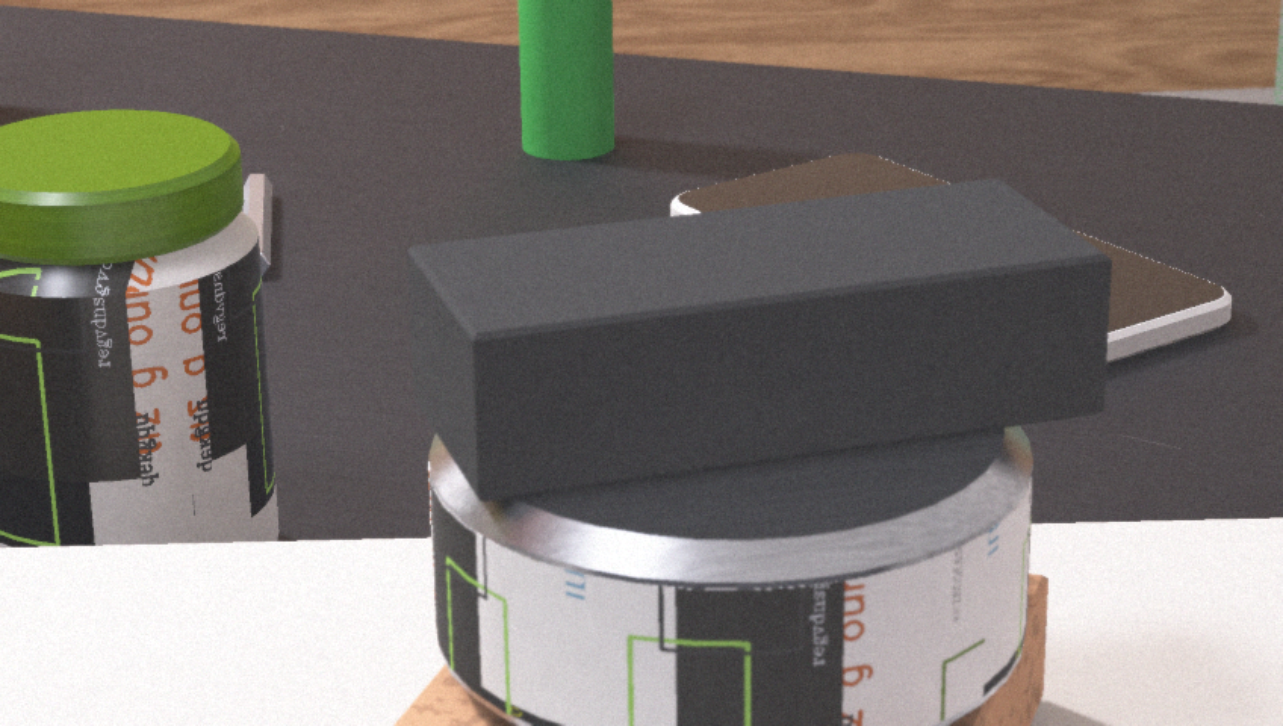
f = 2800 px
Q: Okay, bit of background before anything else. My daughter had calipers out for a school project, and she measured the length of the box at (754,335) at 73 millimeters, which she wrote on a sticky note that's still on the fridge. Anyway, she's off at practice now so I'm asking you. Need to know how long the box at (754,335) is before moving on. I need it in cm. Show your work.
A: Actual size ≈ 7.3 cm, as given
No estimate is needed, so the answer is 7.3 cm.
